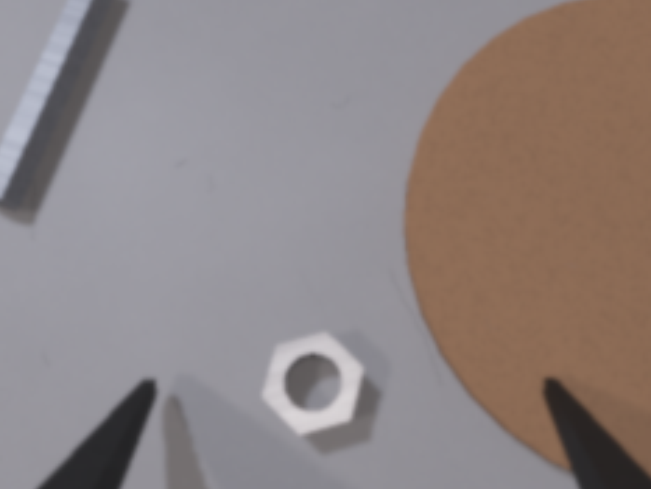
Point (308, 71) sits 5.9 in from the camera.
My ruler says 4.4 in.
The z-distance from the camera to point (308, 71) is 4.4 in.
